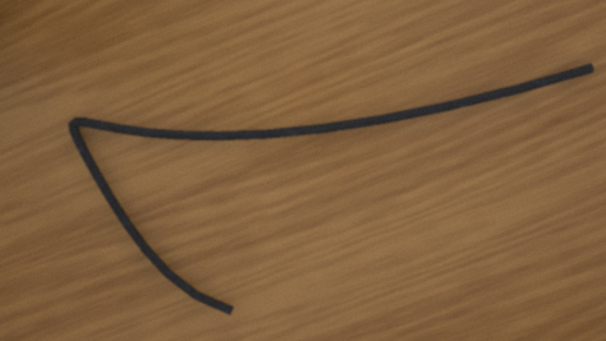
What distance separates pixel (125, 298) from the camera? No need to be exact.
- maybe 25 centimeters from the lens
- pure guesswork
approx. 35 centimeters

